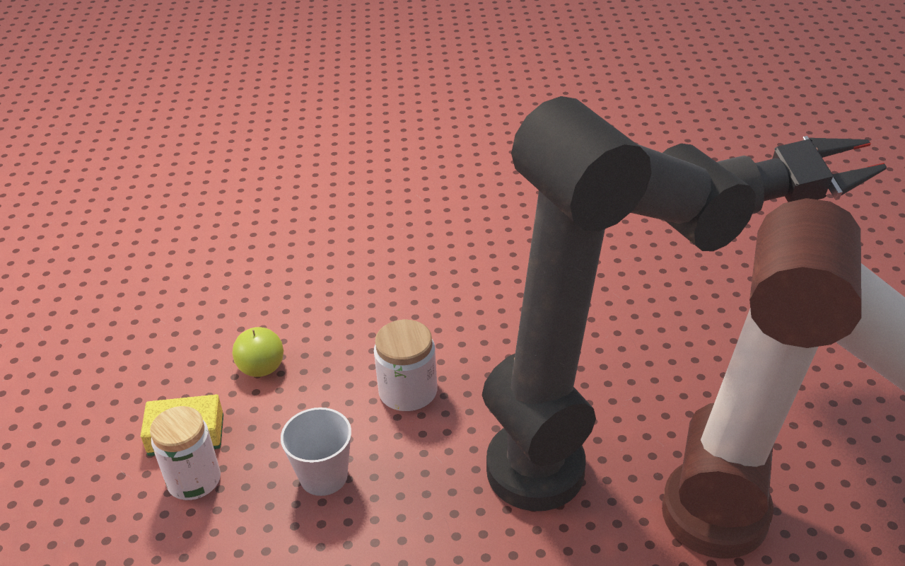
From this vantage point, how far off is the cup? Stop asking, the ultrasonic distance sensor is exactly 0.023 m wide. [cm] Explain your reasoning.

Actual size ≈ 8.7 cm
Edges: (291, 465), (351, 435)
Size in the image = √((351 - 291)² + (465 - 435)²) = 67 px
Focal length ≈ 980 px
Distance = focal length · actual size / size in the image = 980 · 8.7 / 67 = 127.3 cm
